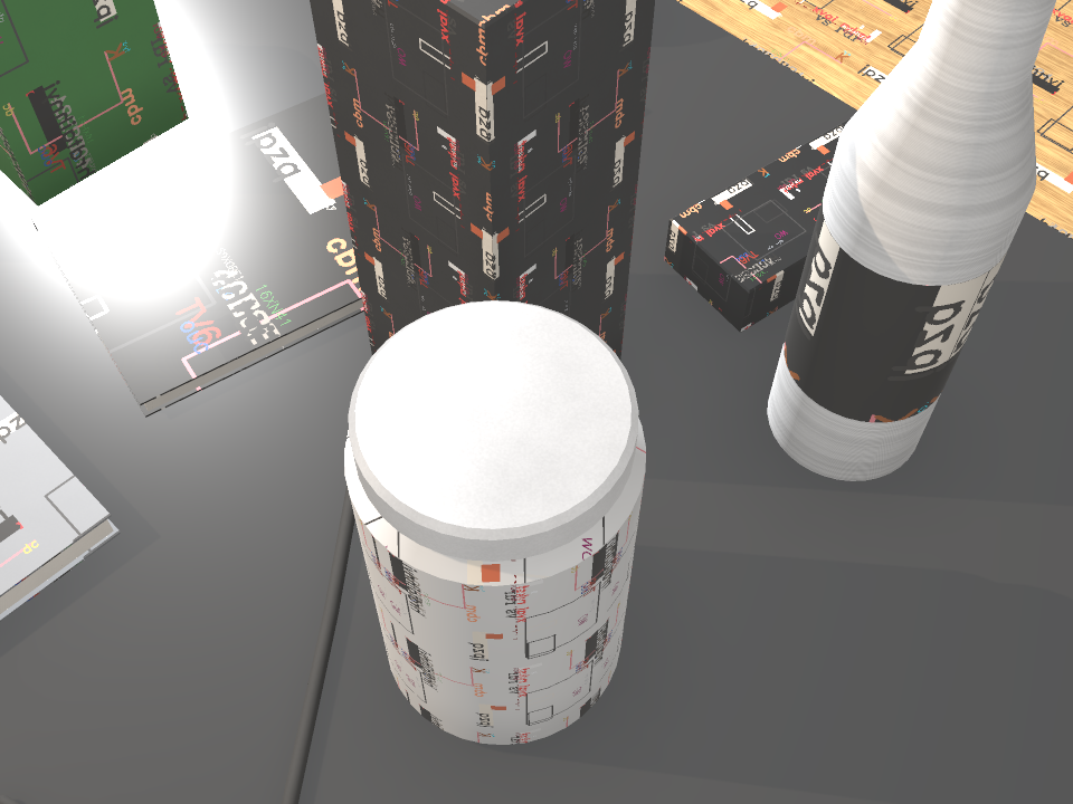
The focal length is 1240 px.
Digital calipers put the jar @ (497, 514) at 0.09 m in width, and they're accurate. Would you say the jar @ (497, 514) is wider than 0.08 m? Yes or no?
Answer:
Yes
